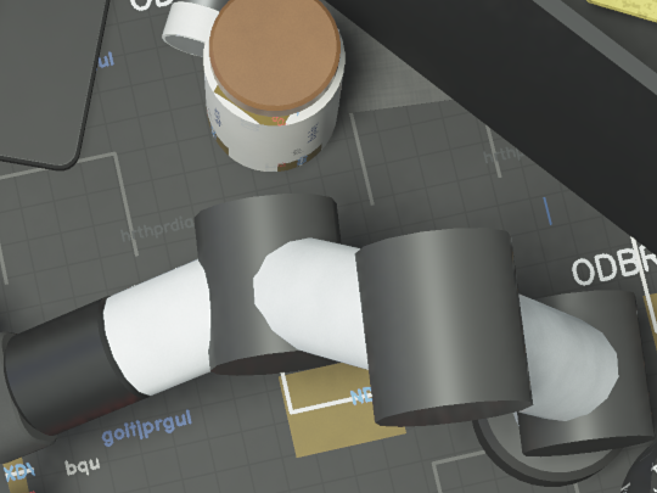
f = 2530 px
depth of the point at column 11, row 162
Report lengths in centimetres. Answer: 127.6 centimeters.
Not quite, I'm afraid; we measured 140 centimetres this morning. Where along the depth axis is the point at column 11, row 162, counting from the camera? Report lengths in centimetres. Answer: 140 centimeters.
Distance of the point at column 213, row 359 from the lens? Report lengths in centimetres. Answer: 115.4 centimeters.
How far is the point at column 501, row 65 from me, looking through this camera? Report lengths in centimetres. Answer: 129.9 centimeters.
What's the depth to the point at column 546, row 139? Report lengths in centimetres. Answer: 135.7 centimeters.
